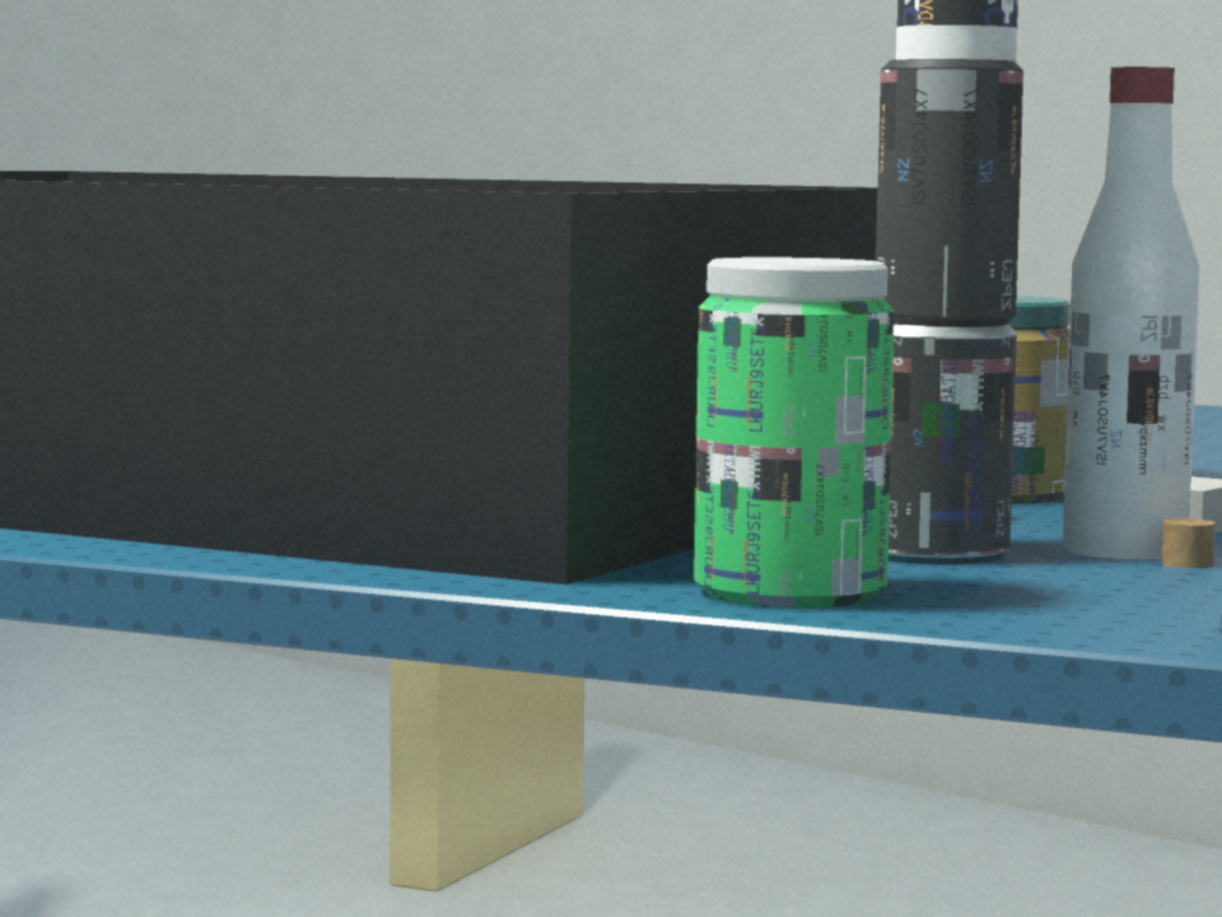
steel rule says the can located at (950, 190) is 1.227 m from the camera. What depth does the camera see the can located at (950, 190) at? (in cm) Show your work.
Depth = 122.7 cm (your figure)
Answer: 122.7 cm
